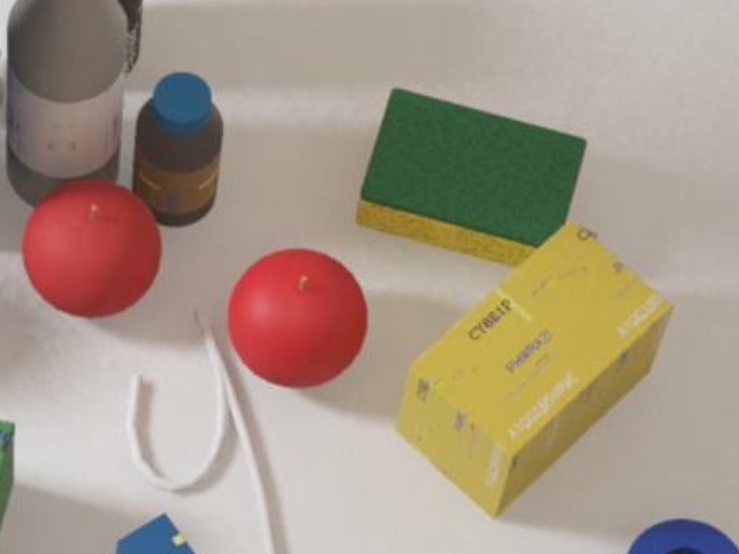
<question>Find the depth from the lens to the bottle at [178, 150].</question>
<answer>around 183 centimeters</answer>
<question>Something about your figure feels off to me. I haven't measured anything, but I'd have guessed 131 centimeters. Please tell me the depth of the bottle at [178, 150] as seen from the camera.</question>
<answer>around 183 centimeters</answer>
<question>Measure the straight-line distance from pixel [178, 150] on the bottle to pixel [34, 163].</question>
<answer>around 8 centimeters</answer>
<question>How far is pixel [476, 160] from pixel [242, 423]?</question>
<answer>around 19 centimeters</answer>
